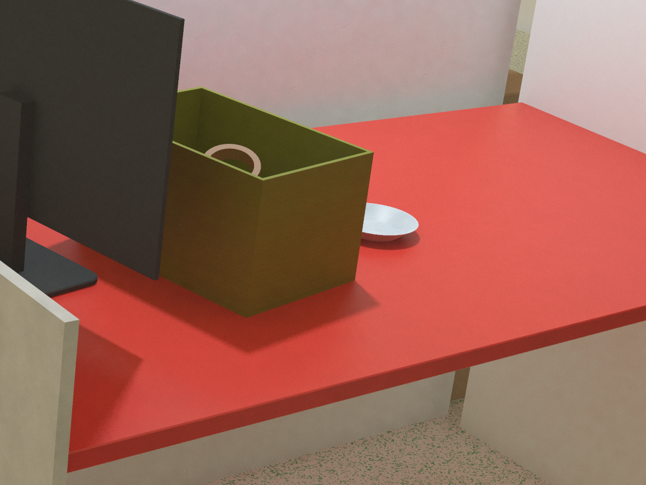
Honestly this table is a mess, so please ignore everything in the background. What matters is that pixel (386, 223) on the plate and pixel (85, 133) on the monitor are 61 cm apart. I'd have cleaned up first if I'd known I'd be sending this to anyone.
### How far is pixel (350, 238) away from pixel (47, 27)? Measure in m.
0.49 metres

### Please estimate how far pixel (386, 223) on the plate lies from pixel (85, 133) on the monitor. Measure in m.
I get 0.61 metres.

